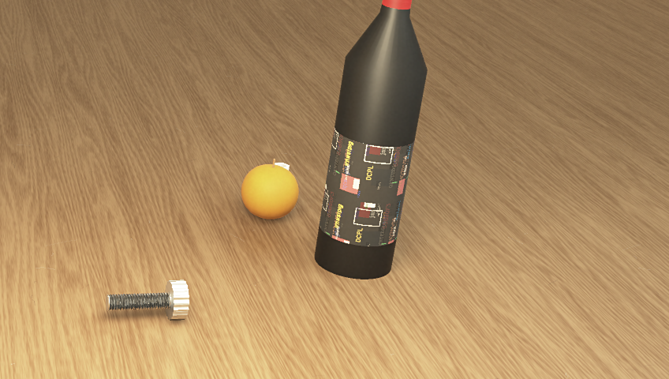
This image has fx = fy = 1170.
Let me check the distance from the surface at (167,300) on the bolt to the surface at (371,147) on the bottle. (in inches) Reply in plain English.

The direct distance between the surface at (167,300) on the bolt and the surface at (371,147) on the bottle works out to 10.6 inches.

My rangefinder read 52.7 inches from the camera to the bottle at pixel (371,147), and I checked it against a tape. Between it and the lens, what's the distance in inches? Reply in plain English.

The distance from the camera to the bottle at pixel (371,147) is 52.7 inches.

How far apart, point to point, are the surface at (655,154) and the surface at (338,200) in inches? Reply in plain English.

Measured point to point, the surface at (655,154) and the surface at (338,200) are 34.8 inches apart.

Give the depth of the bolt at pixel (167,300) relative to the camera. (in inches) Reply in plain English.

Along the camera's viewing axis, the bolt at pixel (167,300) is 48.3 inches out.

